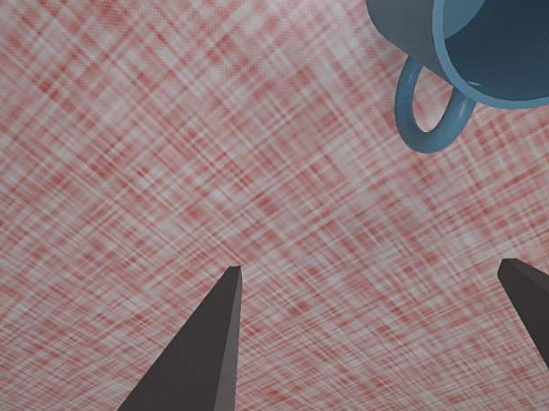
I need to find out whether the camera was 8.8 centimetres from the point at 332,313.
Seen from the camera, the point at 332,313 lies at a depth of 35 centimetres.
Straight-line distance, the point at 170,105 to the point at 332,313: 23.5 centimetres.
